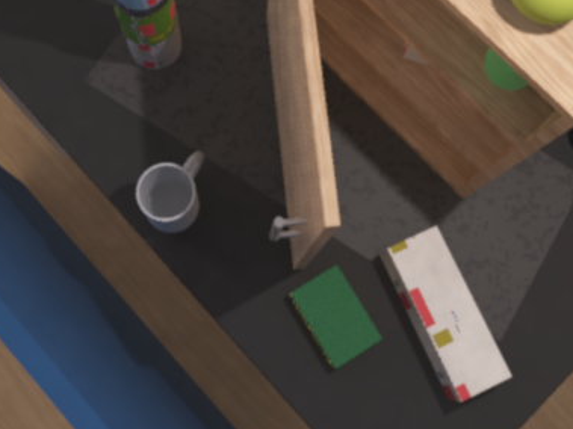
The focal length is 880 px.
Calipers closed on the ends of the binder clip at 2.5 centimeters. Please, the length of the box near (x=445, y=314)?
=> 20.5 centimeters
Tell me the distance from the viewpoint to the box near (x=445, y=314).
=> 111.8 centimeters
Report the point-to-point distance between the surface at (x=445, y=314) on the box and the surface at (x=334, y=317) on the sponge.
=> 14.2 centimeters
